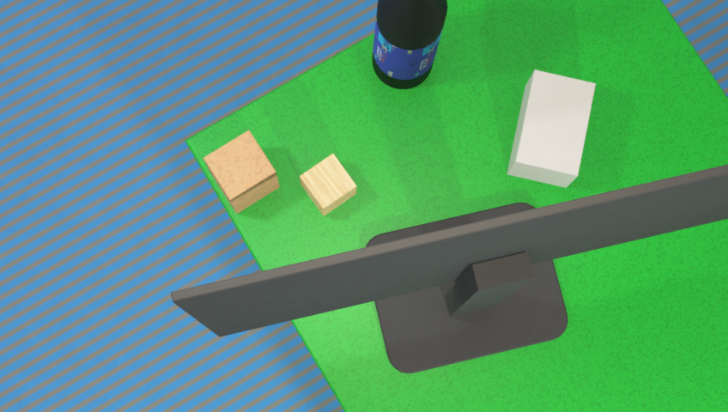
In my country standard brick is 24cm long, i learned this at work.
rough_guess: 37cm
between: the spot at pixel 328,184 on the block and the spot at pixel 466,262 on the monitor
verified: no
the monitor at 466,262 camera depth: 105.4cm
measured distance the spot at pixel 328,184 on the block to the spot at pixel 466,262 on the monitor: 30.9cm
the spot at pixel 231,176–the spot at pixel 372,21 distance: 84.7cm
